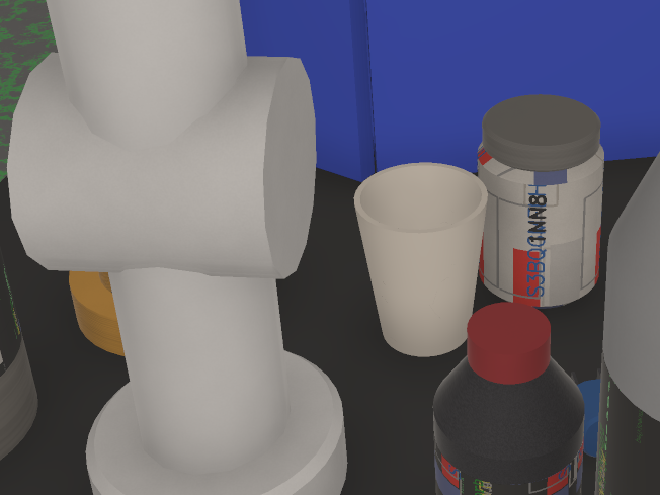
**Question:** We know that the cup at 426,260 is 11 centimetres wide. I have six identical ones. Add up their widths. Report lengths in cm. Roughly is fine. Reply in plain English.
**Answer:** Going by the figure you gave, it's 66 centimetres.

